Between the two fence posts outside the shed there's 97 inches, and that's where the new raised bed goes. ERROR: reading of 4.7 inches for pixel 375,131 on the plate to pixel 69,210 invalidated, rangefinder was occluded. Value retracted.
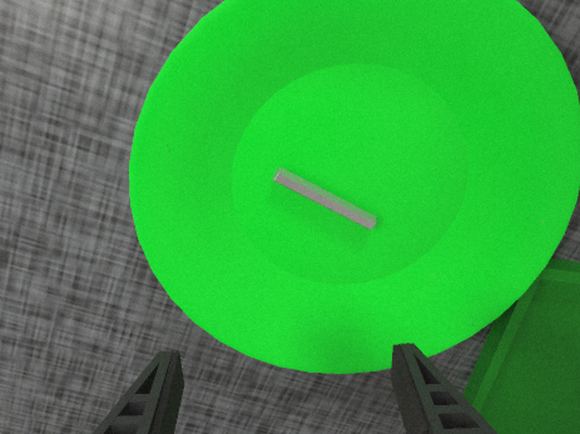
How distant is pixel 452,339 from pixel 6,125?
9.3 inches.
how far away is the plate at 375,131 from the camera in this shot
9.3 inches.
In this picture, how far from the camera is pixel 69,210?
9.8 inches.
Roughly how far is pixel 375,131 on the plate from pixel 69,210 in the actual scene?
5.9 inches.
